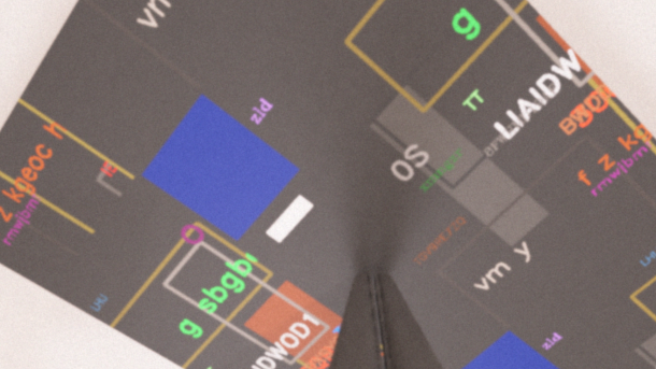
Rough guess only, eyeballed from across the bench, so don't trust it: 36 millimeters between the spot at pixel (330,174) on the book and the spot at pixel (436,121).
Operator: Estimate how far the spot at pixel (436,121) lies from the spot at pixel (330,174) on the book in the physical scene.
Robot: approximately 31 millimeters
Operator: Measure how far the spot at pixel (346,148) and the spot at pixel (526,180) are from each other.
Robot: approximately 50 millimeters
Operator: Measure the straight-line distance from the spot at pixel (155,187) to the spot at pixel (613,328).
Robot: approximately 146 millimeters
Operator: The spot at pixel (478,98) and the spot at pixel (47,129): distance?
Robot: approximately 109 millimeters
